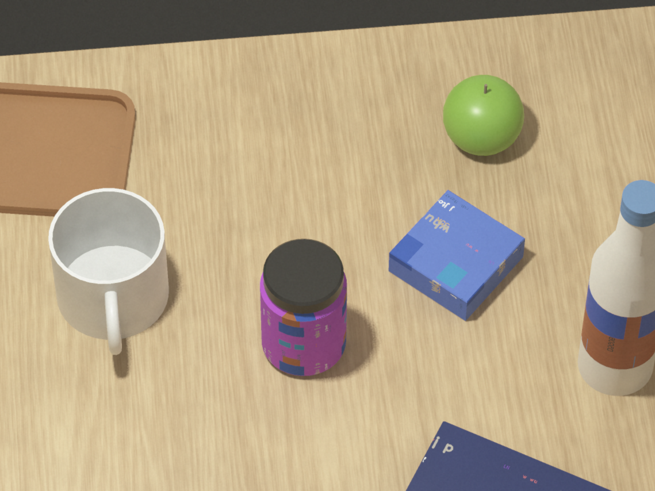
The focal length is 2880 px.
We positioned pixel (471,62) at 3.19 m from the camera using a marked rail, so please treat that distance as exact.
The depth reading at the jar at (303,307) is 2.85 m.
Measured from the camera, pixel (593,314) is 2.86 m away.
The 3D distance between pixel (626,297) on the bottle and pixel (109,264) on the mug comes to 0.57 m.
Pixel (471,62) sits 3.19 m from the camera.
